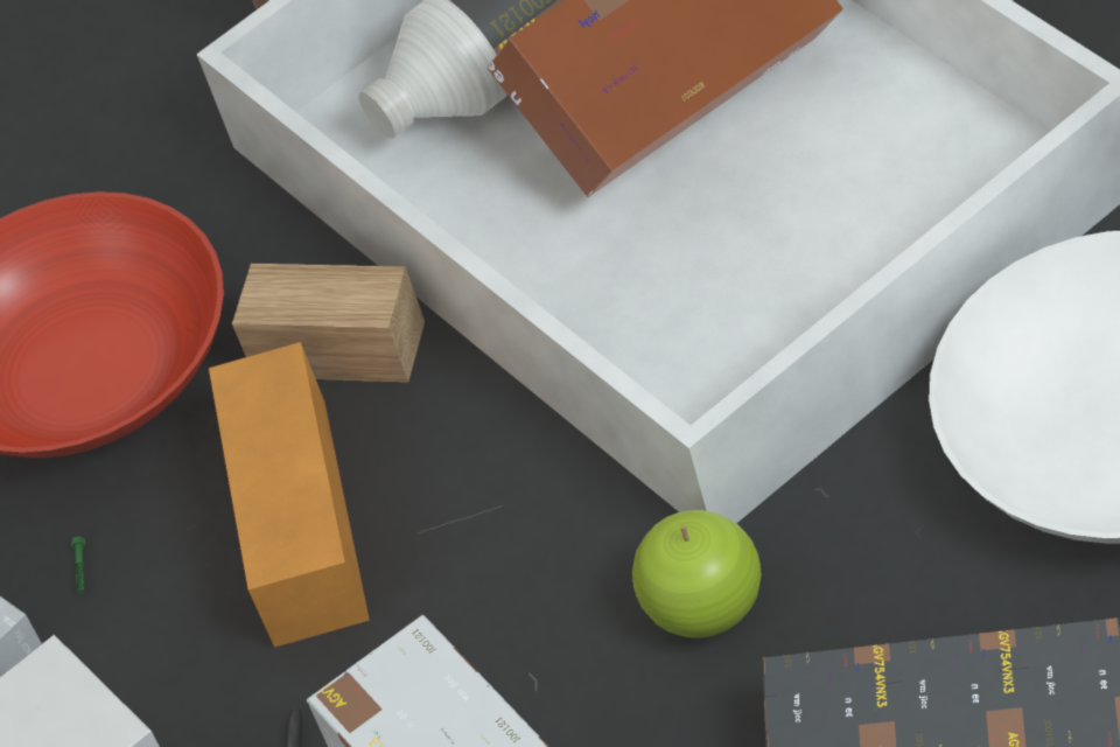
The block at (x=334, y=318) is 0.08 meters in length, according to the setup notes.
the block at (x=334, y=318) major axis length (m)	0.08
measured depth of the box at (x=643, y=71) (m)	1.5
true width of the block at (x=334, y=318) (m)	0.05
